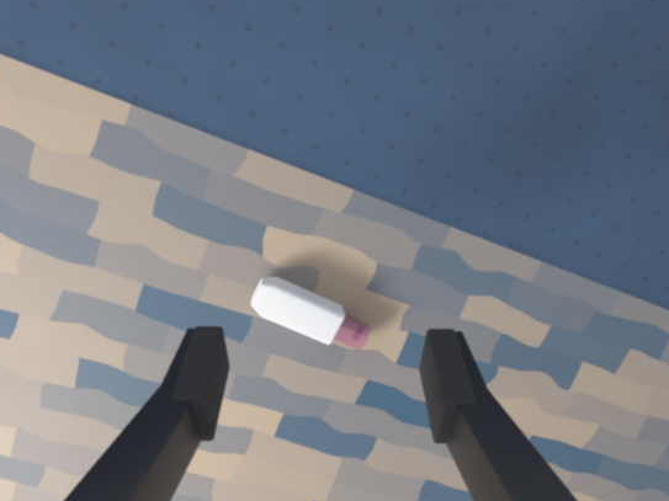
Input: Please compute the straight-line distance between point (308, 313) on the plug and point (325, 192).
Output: The distance from point (308, 313) on the plug to point (325, 192) is 2.1 inches.
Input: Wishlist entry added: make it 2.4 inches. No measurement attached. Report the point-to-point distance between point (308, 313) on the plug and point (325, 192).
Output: The segment joining point (308, 313) on the plug and point (325, 192) has a length of 2.1 inches.
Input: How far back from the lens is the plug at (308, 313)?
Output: The camera depth at the plug at (308, 313) is 7.7 inches.
